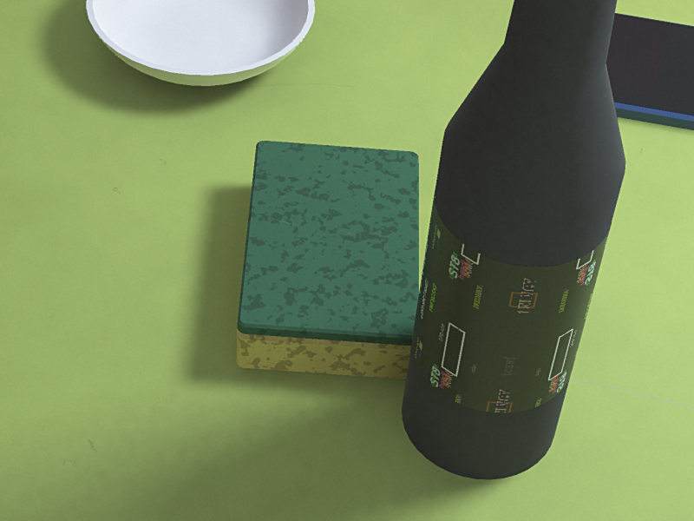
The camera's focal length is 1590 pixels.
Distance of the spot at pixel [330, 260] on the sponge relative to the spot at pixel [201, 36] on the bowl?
7.1 inches

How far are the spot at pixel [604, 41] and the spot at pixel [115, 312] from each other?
10 inches

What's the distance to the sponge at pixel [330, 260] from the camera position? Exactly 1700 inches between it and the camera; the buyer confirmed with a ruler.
I think there's been a mix-up: it looks like 24.8 inches, not 1700 inches.

